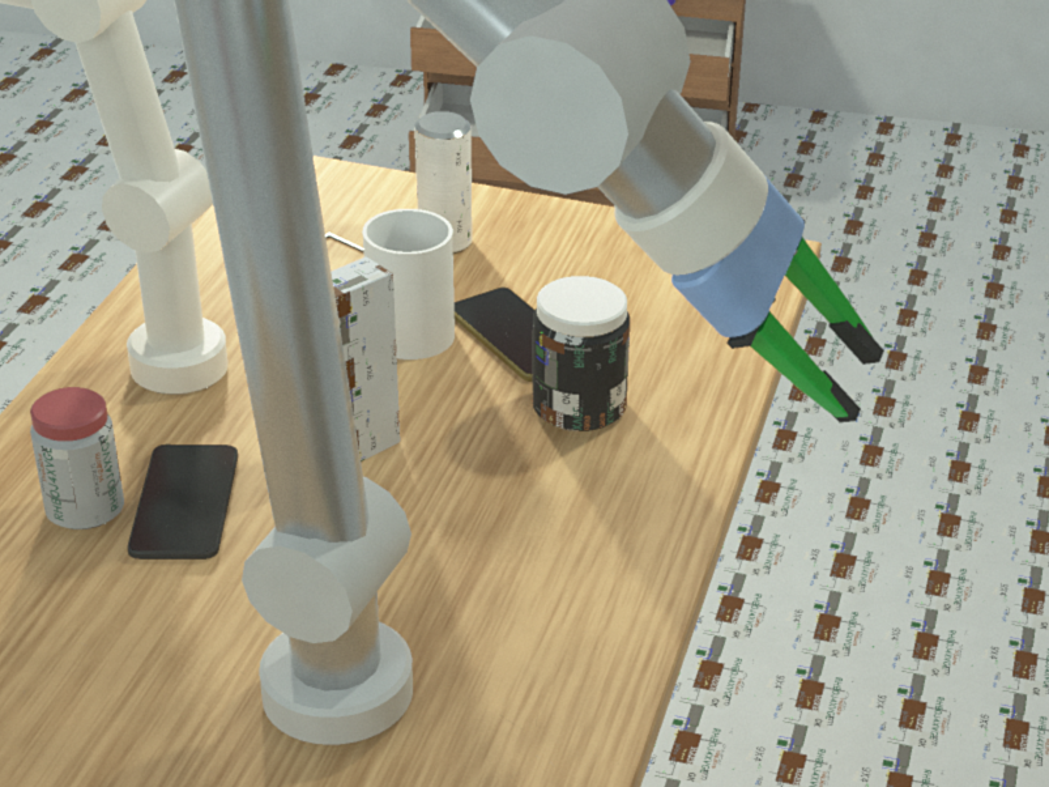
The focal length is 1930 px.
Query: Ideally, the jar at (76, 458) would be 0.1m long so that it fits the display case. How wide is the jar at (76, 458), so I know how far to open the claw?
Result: About 0.06m.
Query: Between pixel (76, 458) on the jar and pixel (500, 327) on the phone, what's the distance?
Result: About 0.44m.
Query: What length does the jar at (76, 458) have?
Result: About 0.11m.
